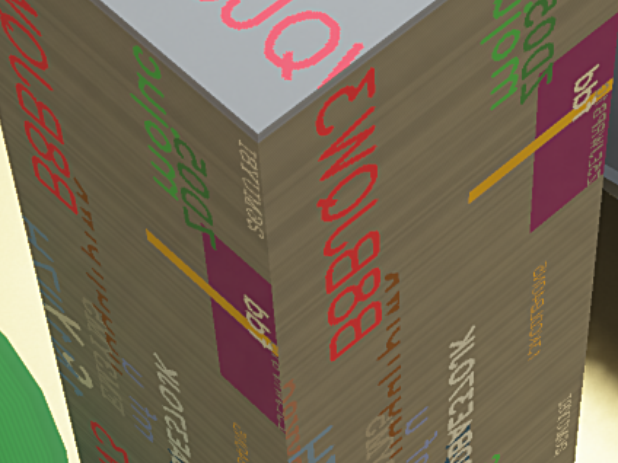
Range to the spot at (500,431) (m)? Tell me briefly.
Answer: Its depth is about 0.493 meters.
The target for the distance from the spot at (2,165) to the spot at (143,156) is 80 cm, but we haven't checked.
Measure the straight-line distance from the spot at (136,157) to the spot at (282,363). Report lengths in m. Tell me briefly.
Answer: Somewhere around 0.041 meters.
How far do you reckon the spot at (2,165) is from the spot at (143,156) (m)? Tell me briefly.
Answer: Roughly 0.227 meters in a straight line.
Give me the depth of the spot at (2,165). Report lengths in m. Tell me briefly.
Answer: Around 0.614 meters.
